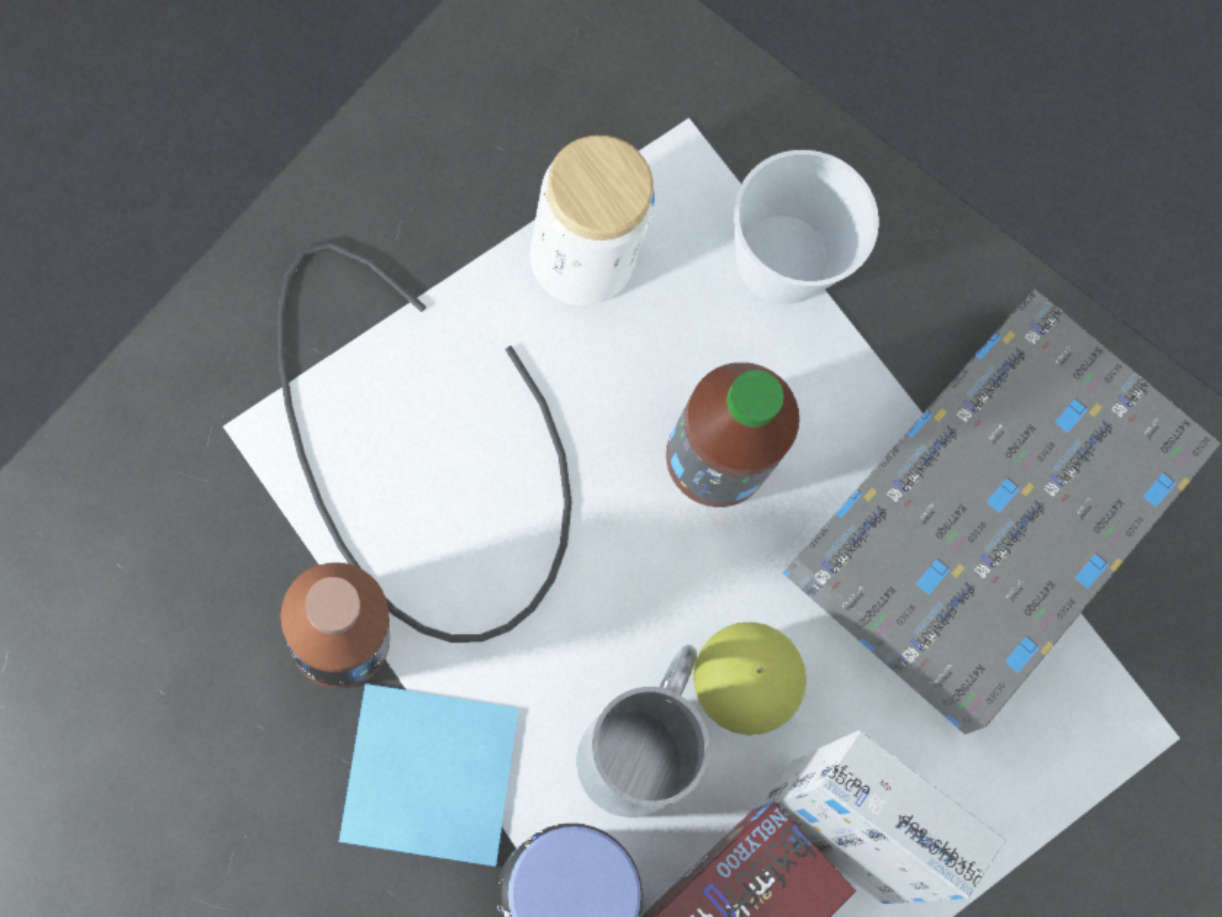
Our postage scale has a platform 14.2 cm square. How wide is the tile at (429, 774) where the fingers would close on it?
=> Width-wise, the tile at (429, 774) comes in at 9.4 cm.
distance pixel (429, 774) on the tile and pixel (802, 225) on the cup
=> The segment joining pixel (429, 774) on the tile and pixel (802, 225) on the cup has a length of 43.1 cm.
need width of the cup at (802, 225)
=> For the cup at (802, 225), the width is 9.4 cm.
